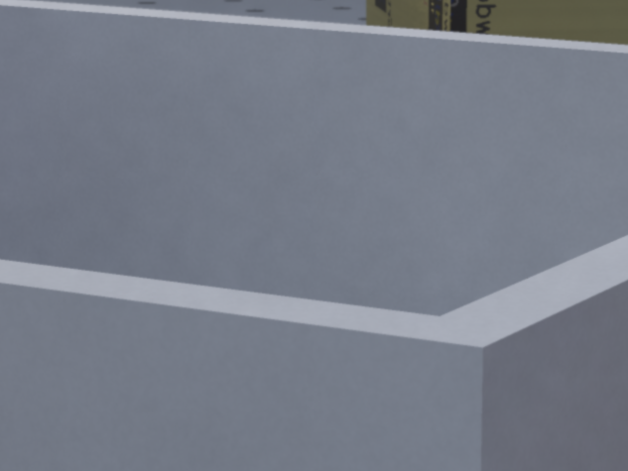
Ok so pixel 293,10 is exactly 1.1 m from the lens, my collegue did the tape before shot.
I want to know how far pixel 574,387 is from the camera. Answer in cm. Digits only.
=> 26.3
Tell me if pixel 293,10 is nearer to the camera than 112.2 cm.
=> yes
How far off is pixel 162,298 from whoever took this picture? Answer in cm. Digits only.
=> 26.3
